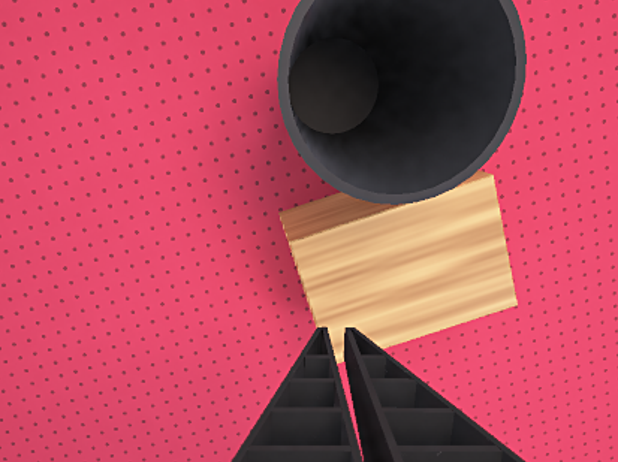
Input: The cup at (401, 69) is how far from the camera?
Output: 223 millimeters
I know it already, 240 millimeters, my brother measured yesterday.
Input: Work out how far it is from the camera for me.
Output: 240 millimeters
